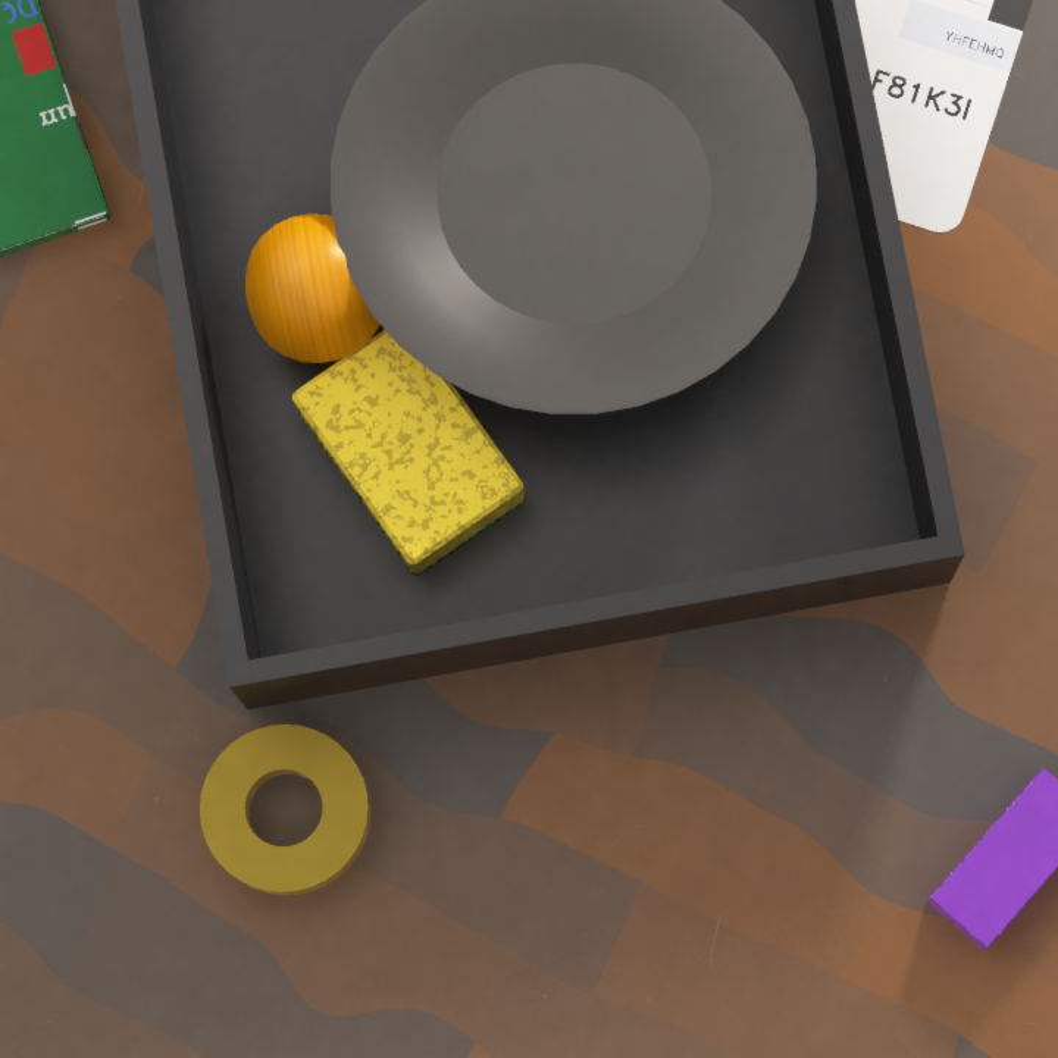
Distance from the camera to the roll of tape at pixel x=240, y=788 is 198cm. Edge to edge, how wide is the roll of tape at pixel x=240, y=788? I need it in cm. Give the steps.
Distance = 198.0 cm (as stated)
Edges: (225, 750), (345, 869)
Size in the image = √((345 − 225)² + (869 − 750)²) = 169 px
Focal length ≈ 3830 px
Real size = distance × size in the image ÷ focal length = 198.0 × 169 ÷ 3830 = 8.7 cm
